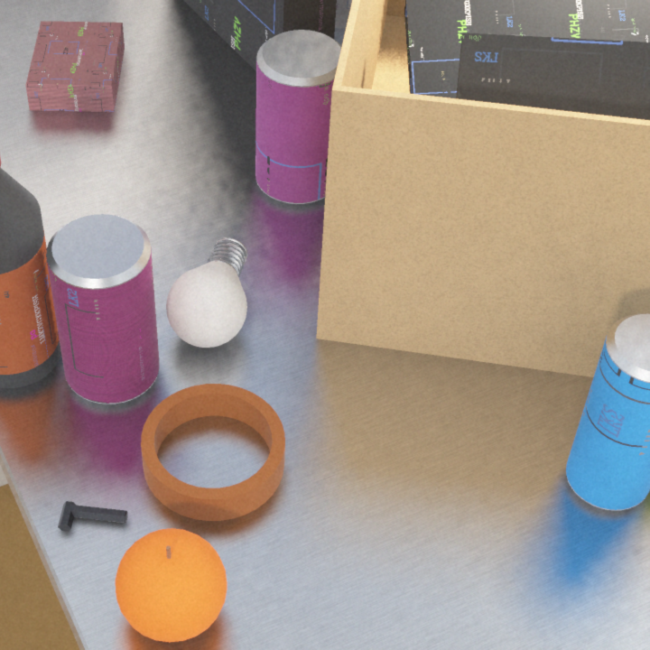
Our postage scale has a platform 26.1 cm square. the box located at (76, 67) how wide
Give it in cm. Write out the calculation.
Distance ≈ 110.3 cm
Endpoints: (31, 65), (121, 67)
Apparent size = sqrt((121 - 31)^2 + (67 - 65)^2) = 90 px
Focal length ≈ 1310 px
Real size = distance * apparent size / focal length = 110.3 * 90 / 1310 = 7.6 cm
